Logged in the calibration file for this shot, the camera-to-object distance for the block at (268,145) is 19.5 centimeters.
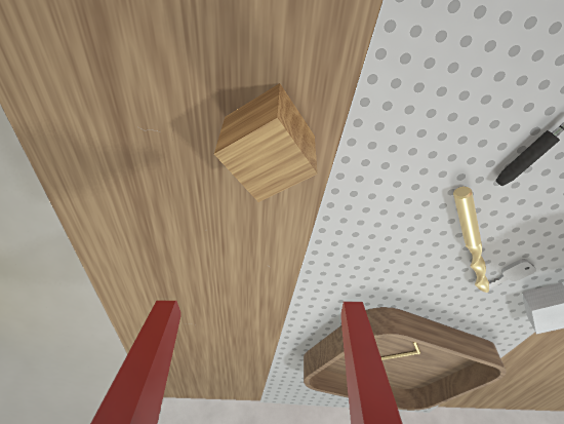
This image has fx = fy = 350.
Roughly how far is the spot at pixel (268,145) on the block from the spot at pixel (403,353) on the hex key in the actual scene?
37.6 centimeters
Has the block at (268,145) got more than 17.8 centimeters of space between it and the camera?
yep
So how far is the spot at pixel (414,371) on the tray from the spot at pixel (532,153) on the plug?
37.1 centimeters
